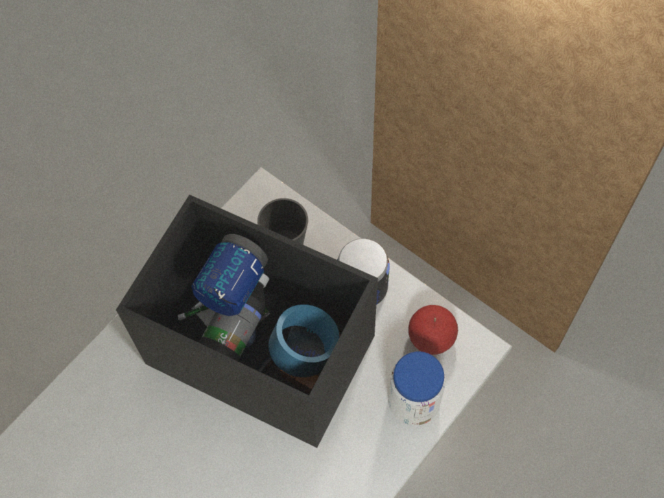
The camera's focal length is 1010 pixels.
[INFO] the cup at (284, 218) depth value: 1.64 meters
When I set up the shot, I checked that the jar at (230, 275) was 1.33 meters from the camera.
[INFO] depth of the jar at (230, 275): 1.33 meters
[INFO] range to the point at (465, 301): 2.28 meters
